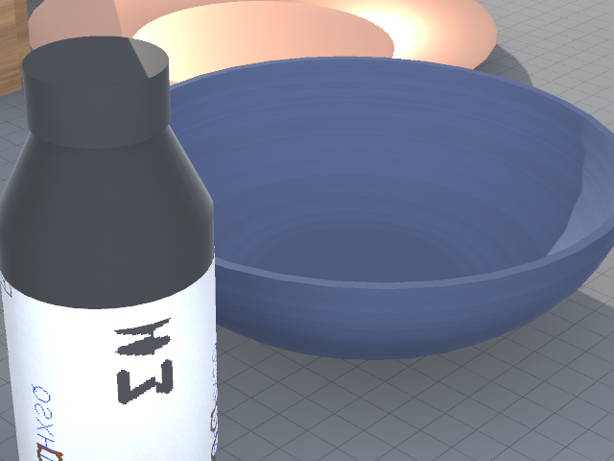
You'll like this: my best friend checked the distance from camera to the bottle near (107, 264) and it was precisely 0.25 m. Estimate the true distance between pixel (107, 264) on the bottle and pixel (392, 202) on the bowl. 0.18 m
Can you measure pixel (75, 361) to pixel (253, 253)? 0.136 m
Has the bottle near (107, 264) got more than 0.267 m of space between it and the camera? Nope
